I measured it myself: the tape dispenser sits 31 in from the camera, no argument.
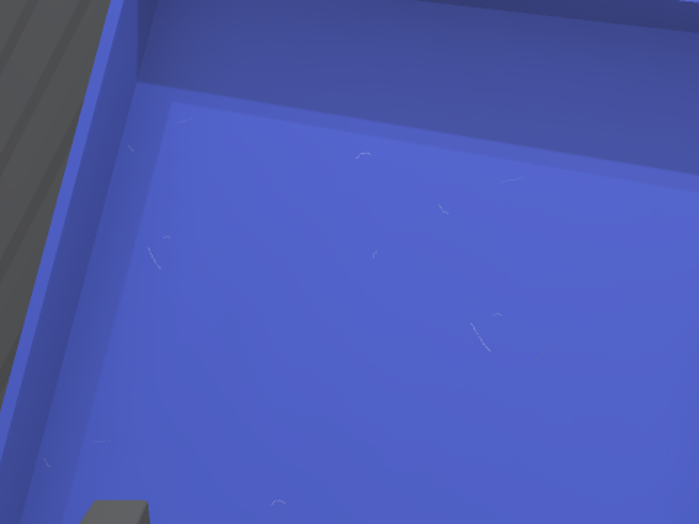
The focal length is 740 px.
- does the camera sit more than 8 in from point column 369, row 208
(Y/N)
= Y
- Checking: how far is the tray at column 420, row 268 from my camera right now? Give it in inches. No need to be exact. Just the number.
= 10
